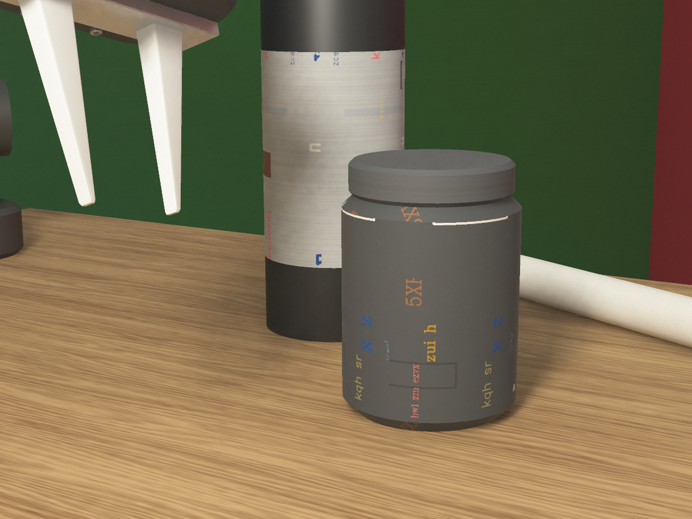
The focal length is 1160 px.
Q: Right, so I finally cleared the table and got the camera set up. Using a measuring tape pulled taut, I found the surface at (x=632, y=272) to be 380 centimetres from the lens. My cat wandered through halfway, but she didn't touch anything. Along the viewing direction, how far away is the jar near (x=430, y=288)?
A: 45.9 centimetres.
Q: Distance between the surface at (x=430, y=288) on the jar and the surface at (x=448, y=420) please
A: 5.6 centimetres.
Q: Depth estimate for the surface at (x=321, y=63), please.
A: 57.3 centimetres.
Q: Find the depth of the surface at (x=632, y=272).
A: 380 centimetres.
